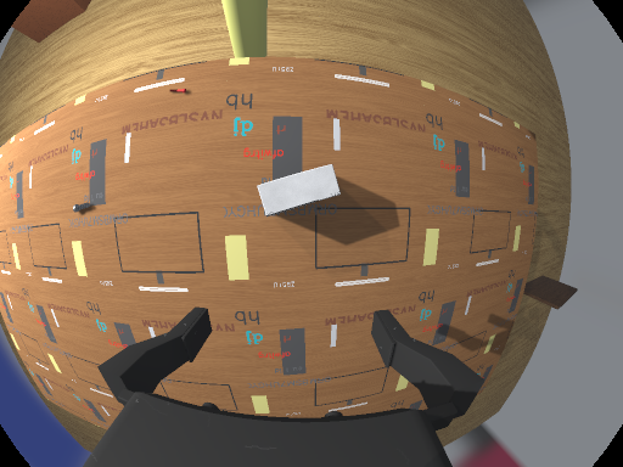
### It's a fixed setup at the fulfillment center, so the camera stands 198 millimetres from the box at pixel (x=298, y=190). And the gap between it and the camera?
In camera coordinates, the box at pixel (x=298, y=190) has a depth of 198 millimetres.

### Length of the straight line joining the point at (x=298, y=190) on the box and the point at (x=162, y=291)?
Going straight from the point at (x=298, y=190) on the box to the point at (x=162, y=291) covers 214 millimetres.

